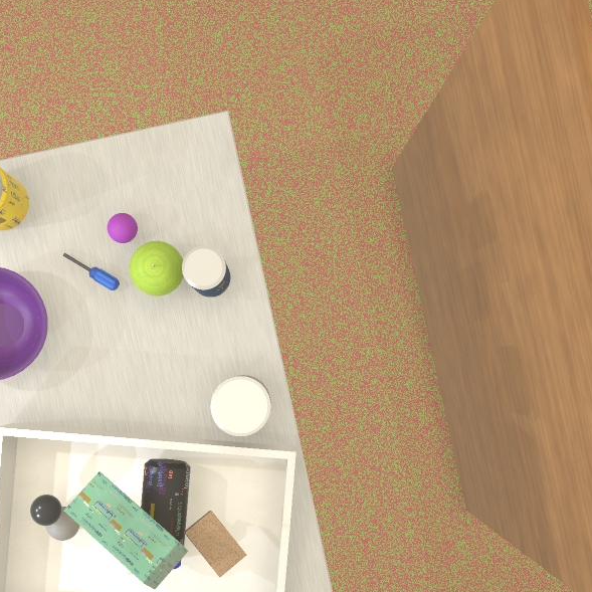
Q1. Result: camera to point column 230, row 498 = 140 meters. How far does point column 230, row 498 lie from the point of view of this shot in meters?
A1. About 1.225 meters, going by the photo. Is 140 meters a typo?

